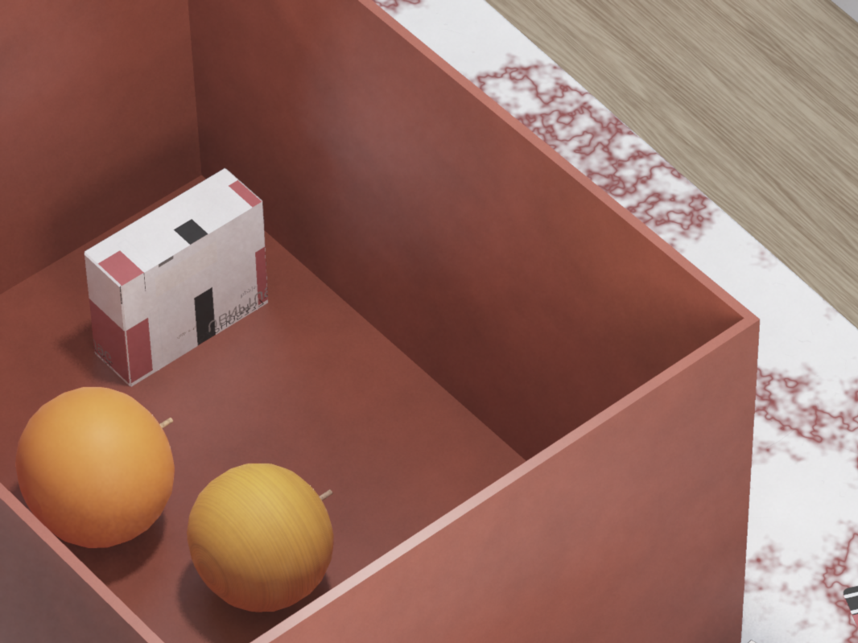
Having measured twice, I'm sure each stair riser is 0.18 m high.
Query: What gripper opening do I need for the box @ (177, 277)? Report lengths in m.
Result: 0.1 m
